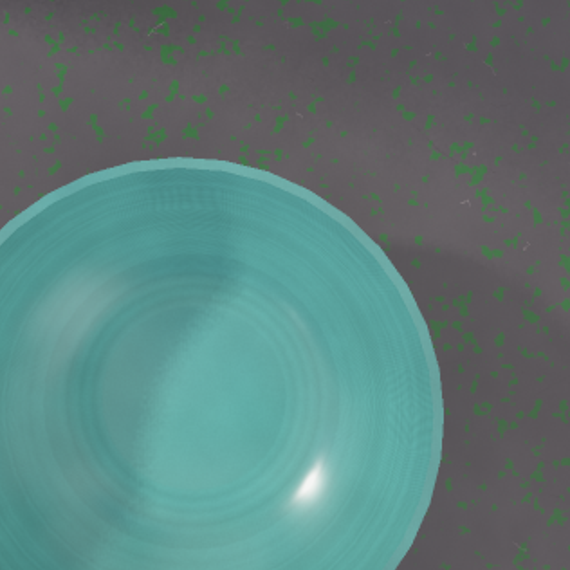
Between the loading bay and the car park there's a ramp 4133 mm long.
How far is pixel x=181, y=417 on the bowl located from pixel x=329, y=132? 112 mm
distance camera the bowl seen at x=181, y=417 224 mm
